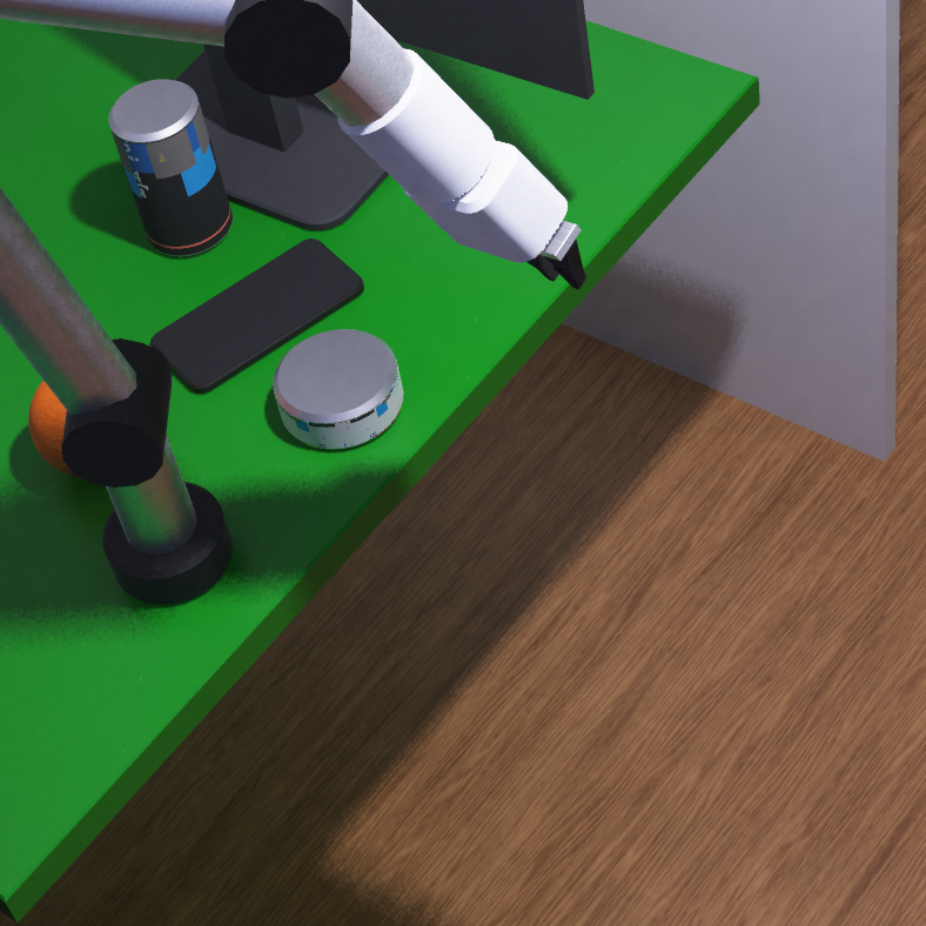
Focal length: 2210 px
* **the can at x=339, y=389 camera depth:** 1.47 m
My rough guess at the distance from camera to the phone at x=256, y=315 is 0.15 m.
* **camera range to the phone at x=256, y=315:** 1.57 m
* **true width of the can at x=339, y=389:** 0.08 m
